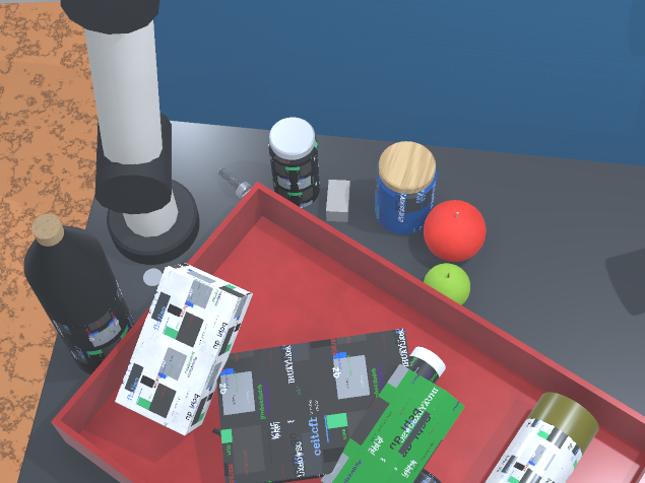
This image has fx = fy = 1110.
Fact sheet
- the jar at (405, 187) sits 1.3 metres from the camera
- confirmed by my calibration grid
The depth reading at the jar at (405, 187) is 1.3 metres.
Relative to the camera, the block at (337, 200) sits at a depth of 1.395 metres.
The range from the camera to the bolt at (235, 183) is 1.422 metres.
